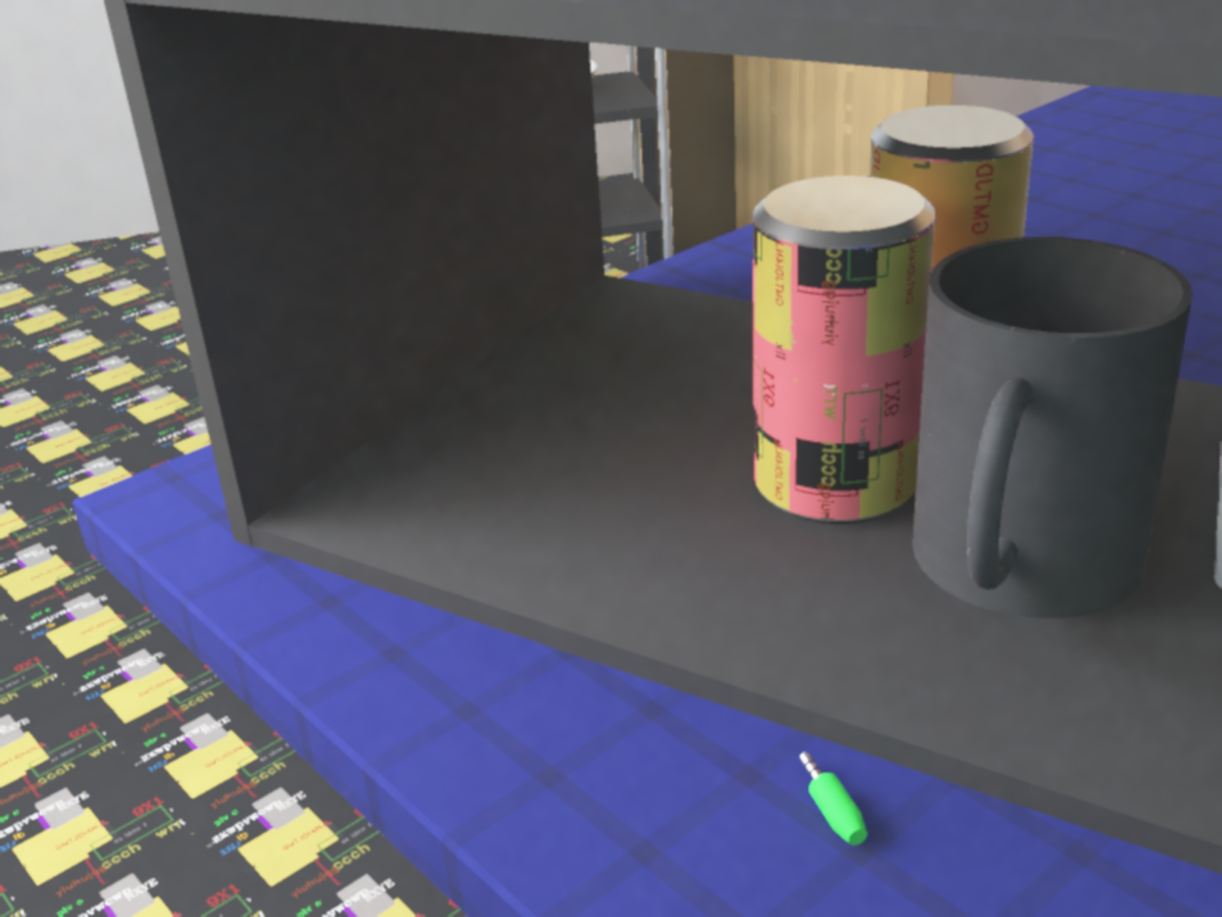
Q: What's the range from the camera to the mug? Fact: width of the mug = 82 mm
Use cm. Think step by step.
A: True size ≈ 8.2 cm (as stated)
Endpoints: (921, 405), (1166, 446)
Apparent size = √((1166 − 921)² + (446 − 405)²) = 248 px
Focal length ≈ 1360 px
Depth = focal length × true size / apparent size = 1360 × 8.2 / 248 = 45.0 cm
